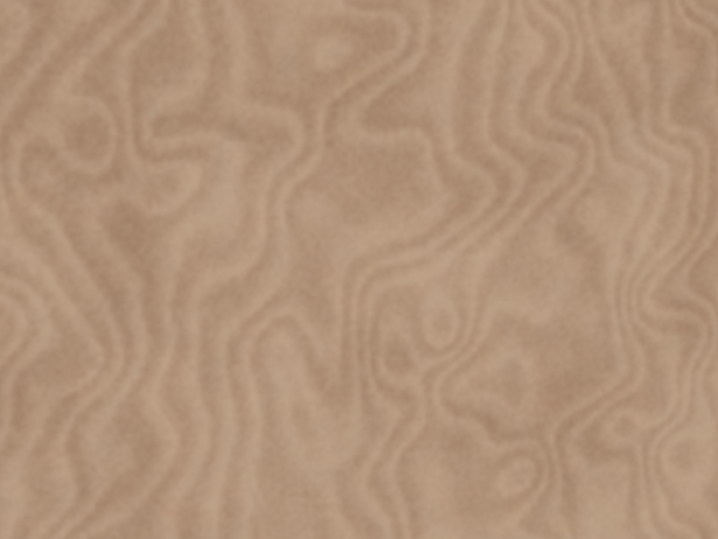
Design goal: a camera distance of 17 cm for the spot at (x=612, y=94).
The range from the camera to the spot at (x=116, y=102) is 20 cm.
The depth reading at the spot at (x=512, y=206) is 22 cm.
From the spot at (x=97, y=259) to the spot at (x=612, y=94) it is 6 cm.
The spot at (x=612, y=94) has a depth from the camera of 23 cm.
